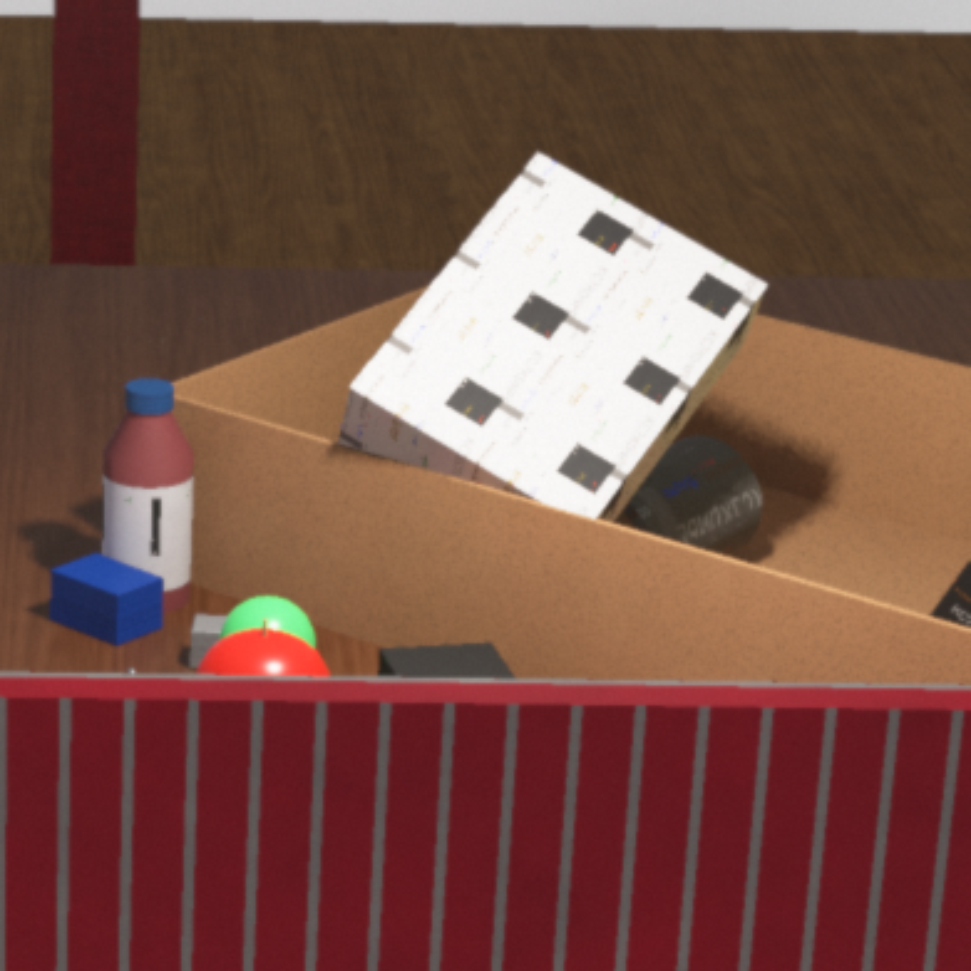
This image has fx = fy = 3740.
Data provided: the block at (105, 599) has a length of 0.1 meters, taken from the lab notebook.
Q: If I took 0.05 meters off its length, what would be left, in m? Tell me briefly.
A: That comes to 0.05 meters.
